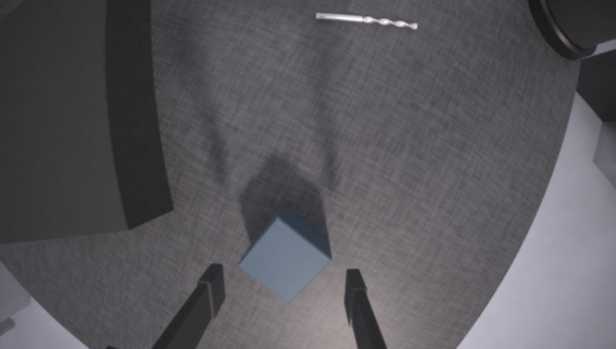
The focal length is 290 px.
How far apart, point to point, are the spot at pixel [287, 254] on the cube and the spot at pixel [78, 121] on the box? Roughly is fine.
15 centimetres

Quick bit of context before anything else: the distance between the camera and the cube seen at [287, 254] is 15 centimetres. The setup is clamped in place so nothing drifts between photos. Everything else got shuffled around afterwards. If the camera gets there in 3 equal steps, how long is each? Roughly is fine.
5 centimetres

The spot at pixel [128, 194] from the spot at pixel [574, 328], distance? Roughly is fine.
203 centimetres

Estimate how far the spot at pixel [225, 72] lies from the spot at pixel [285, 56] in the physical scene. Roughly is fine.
4 centimetres

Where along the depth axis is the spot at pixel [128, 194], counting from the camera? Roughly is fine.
14 centimetres

